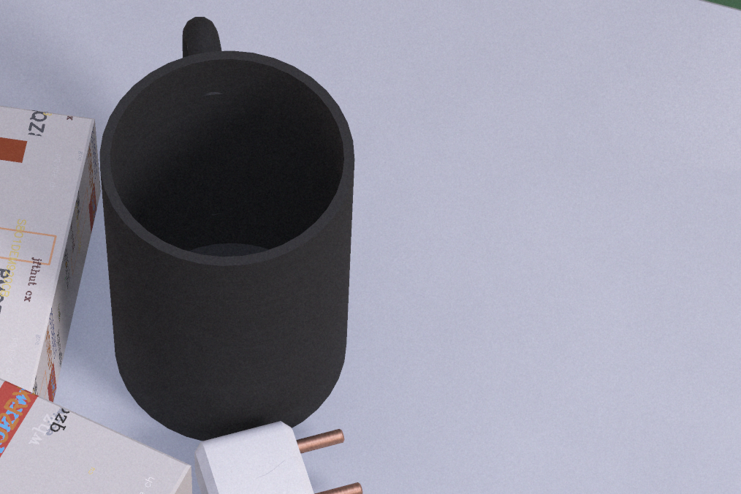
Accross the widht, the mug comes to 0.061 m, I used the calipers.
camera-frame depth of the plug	0.837 m
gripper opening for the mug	0.061 m
